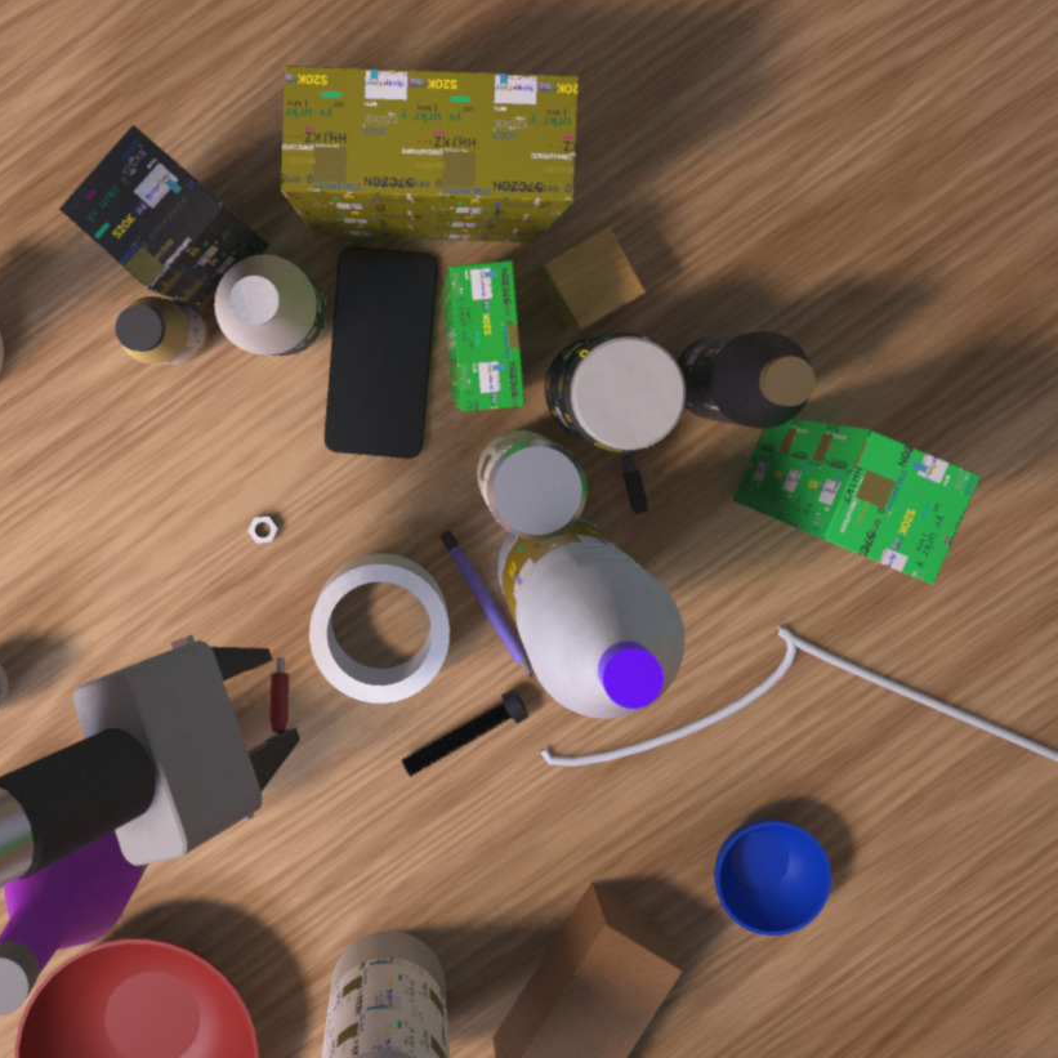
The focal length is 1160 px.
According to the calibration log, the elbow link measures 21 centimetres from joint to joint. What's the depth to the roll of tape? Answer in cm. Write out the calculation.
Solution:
True span ≈ 10.0 cm
Endpoints: (309, 628), (449, 628)
Span in pixels = 449 − 309 = 140 px
Depth = focal length × true span ÷ span in pixels = 1160 × 10.0 ÷ 140 = 82.9 cm
